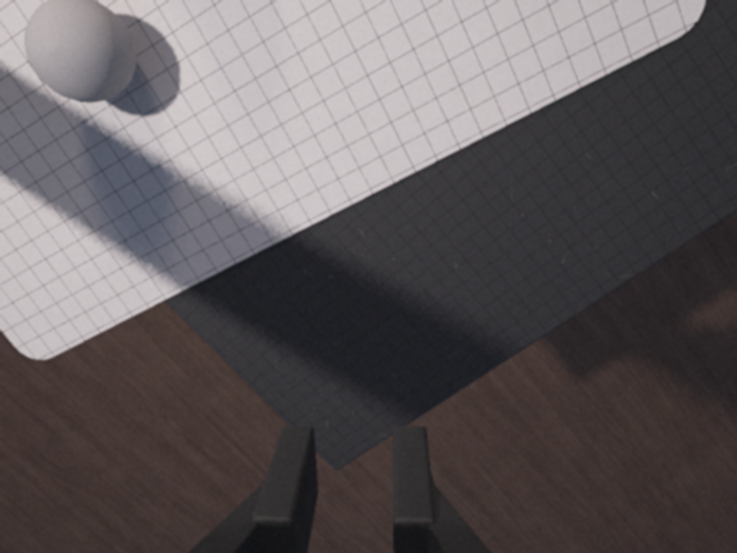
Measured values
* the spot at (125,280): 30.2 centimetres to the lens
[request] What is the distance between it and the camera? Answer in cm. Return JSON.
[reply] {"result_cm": 30.2}
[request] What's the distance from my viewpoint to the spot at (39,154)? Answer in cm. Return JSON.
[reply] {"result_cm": 28.1}
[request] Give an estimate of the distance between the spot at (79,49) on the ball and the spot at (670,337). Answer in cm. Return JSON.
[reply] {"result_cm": 109.2}
